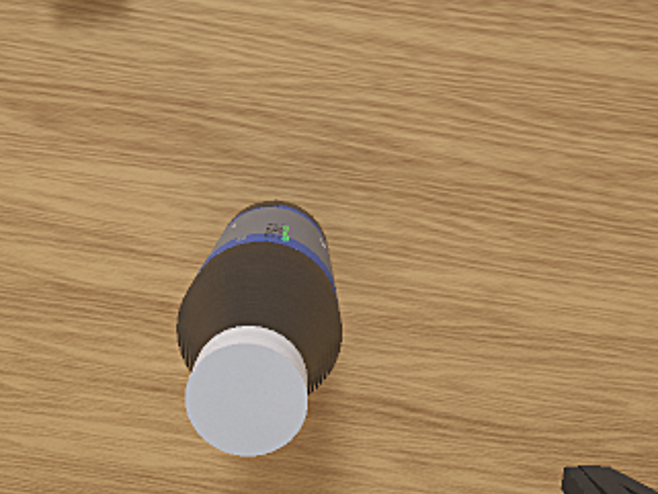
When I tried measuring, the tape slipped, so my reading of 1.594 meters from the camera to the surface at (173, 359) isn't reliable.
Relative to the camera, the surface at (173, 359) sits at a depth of 0.327 meters.
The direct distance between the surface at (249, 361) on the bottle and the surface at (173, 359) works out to 0.185 meters.
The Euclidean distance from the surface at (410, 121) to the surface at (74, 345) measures 0.197 meters.
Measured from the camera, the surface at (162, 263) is 0.317 meters away.
